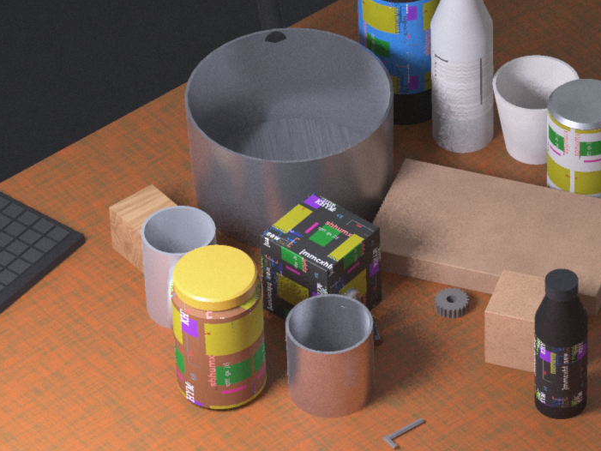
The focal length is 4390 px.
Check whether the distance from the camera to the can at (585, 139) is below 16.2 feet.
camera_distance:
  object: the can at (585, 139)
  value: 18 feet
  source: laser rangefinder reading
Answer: No
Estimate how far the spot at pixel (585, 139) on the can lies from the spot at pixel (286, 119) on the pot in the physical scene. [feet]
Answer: It comes to 1.4 feet.
